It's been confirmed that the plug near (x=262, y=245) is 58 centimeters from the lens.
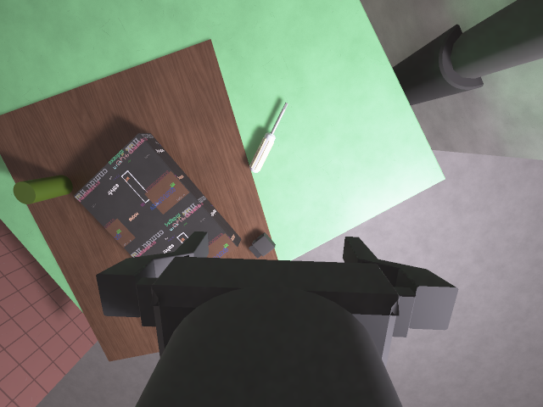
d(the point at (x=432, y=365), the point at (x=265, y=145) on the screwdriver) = 229.7 centimeters
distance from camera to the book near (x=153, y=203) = 54.6 centimeters
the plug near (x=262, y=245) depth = 58 centimeters
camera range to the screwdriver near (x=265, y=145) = 52.4 centimeters
